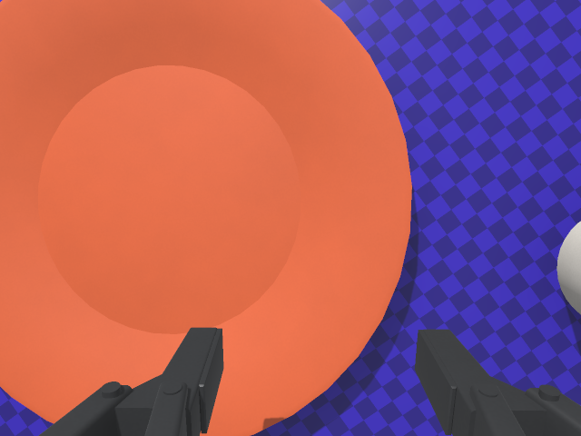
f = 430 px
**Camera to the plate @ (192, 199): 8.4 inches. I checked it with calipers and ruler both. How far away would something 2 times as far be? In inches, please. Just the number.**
16.8

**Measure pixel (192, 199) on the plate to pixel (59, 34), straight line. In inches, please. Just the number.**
3.9

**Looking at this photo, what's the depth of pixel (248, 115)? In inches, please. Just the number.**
8.3

